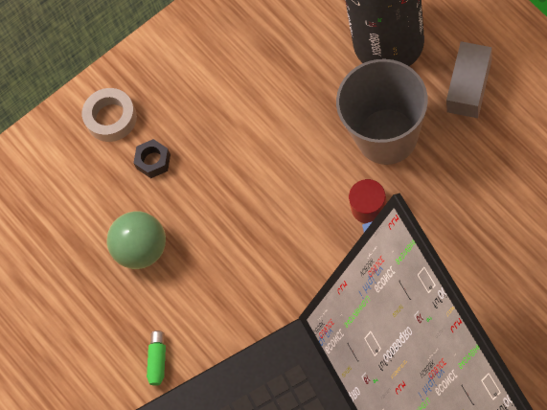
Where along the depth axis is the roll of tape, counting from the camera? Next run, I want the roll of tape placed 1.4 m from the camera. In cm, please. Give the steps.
Physical span ≈ 5.1 cm
Opposite edges: (86, 126), (131, 103)
Apparent span = √((131 - 86)² + (126 - 103)²) = 51 px
Focal length ≈ 1620 px
Distance from the camera = focal length × physical span / apparent span = 1620 × 5.1 / 51 = 162.0 cm
